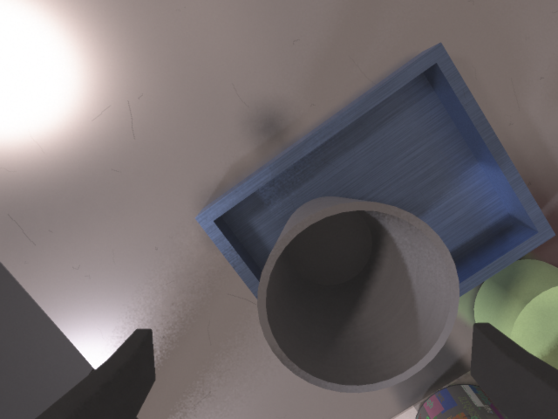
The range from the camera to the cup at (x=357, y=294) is 21 cm.
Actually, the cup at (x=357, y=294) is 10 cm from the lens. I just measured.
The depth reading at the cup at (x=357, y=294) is 10 cm.
